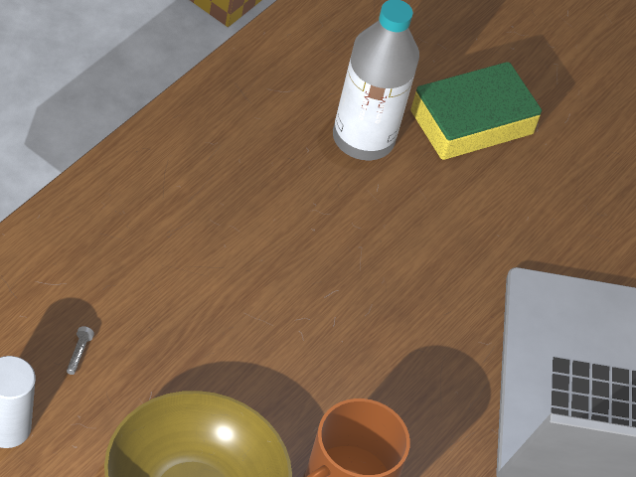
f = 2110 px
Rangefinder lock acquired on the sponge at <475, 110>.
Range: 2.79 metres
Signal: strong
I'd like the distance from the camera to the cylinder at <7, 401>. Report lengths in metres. 2.35 metres
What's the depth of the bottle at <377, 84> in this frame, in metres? 2.66 metres
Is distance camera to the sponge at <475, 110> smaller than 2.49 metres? no
